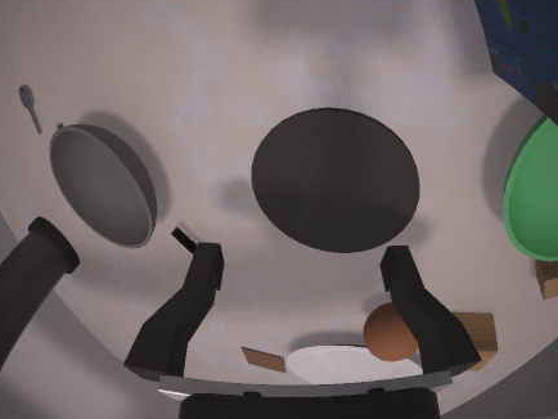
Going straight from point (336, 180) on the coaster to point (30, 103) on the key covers 0.251 m.
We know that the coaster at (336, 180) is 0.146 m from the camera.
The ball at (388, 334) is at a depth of 0.169 m.
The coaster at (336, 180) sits 0.146 m from the camera.
